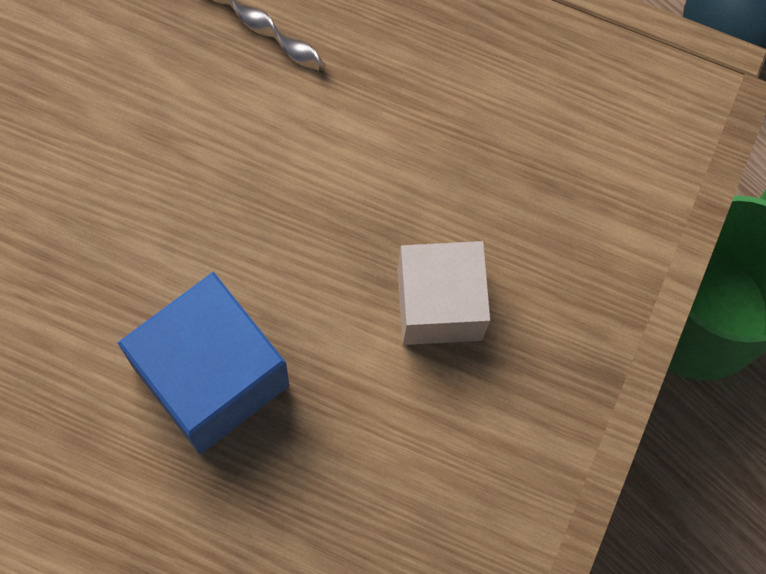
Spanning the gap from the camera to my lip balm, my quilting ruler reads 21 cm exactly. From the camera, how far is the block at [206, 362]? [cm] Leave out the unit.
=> 48.9
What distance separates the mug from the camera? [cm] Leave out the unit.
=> 83
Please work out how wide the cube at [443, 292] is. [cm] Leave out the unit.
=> 3.2
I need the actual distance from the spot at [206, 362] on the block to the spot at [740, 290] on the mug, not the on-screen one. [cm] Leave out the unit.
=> 44.7
